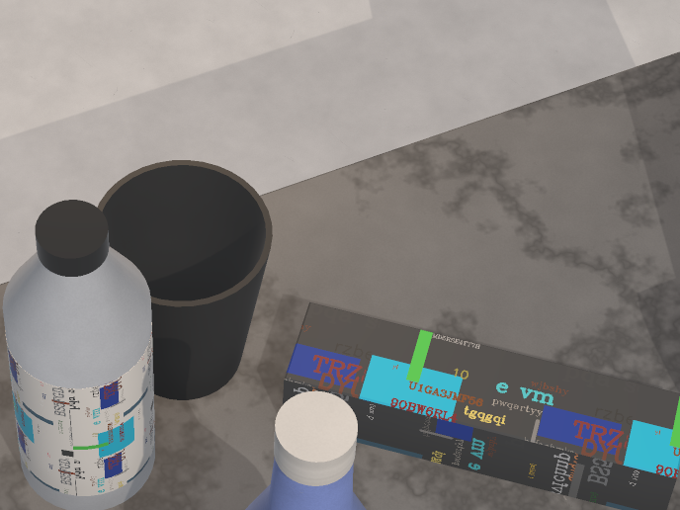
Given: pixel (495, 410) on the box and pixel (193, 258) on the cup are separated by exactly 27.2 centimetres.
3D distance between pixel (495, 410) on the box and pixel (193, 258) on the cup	27.2 centimetres.
